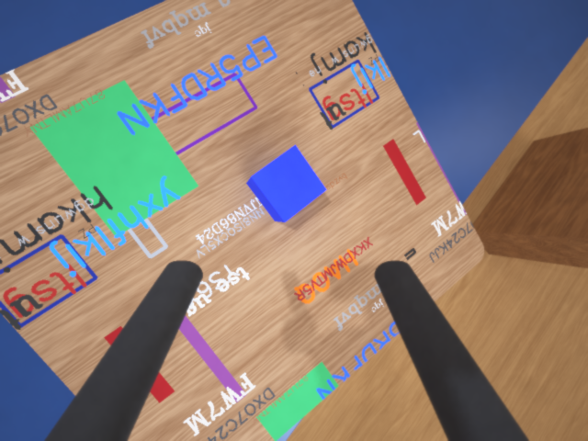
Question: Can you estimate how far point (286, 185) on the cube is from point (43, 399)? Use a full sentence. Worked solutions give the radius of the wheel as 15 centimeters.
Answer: A straight line from point (286, 185) on the cube to point (43, 399) would be 27.5 centimeters long.

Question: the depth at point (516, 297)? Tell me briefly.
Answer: In camera coordinates, point (516, 297) has a depth of 159 centimeters.

